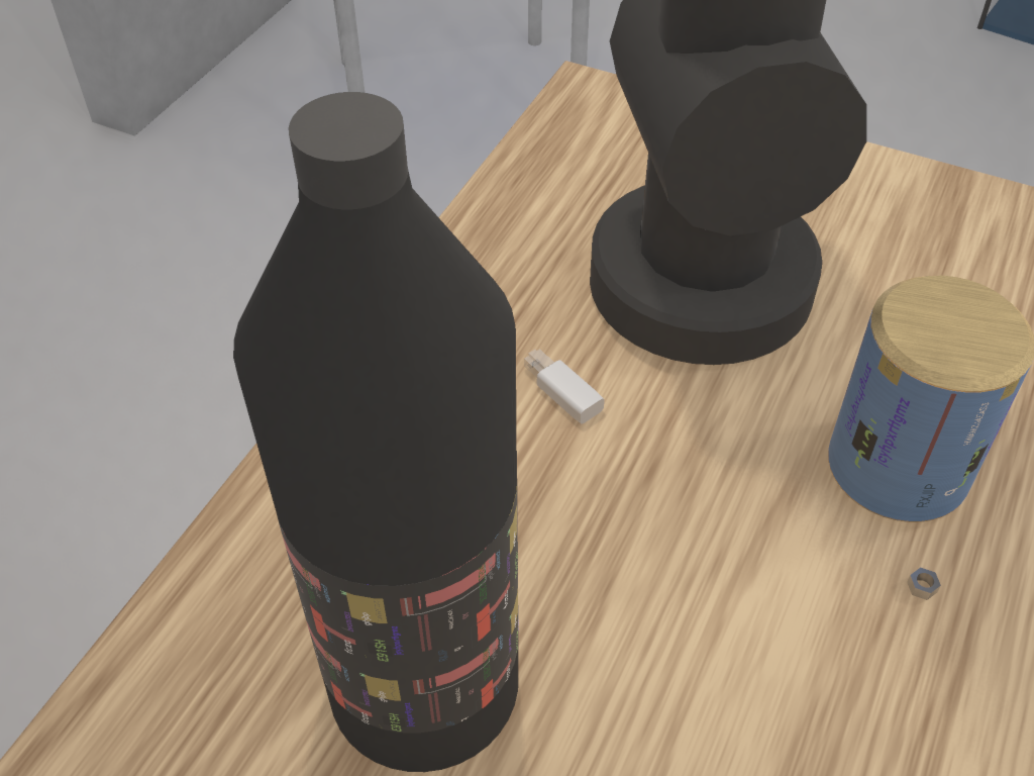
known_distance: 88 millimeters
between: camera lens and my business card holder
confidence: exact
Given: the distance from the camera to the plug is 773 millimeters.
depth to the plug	773 millimeters.
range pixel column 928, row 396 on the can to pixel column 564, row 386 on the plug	240 millimeters.
